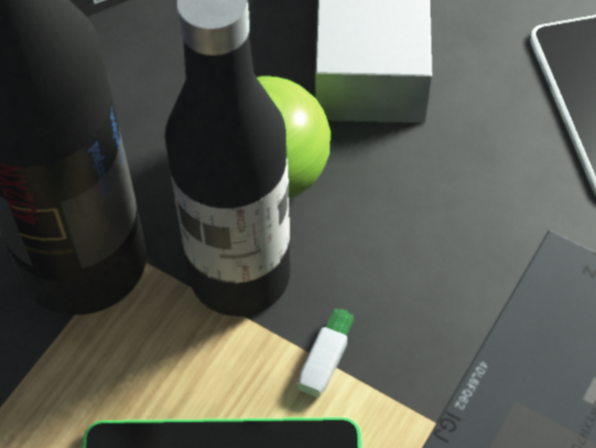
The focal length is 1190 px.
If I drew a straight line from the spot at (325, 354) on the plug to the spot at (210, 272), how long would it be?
7.9 cm.
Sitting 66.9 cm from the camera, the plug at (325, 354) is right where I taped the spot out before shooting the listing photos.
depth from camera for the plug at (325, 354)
66.9 cm.
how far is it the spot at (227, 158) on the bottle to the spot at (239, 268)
9.7 cm.
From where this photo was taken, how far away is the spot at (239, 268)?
64.9 cm.
